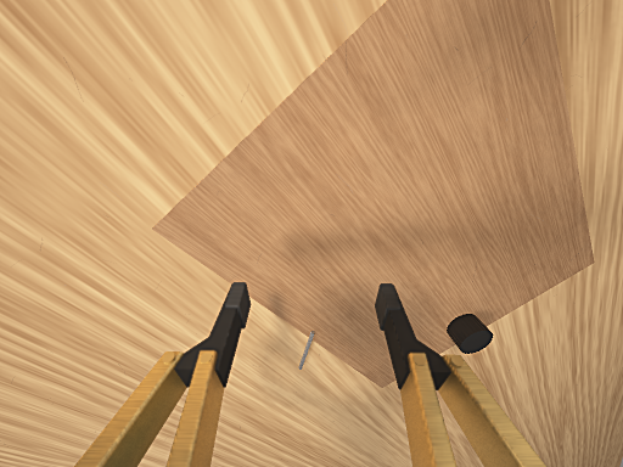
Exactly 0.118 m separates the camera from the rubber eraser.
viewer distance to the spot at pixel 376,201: 0.172 m
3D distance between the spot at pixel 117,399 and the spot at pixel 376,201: 0.296 m
